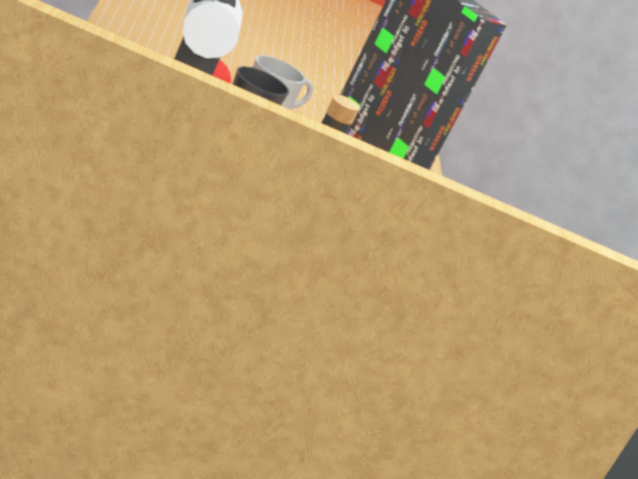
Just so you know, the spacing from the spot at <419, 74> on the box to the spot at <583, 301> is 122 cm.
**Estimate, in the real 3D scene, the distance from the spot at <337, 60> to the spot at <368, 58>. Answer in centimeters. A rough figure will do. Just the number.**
51

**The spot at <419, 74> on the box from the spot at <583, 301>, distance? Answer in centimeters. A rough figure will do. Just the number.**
122

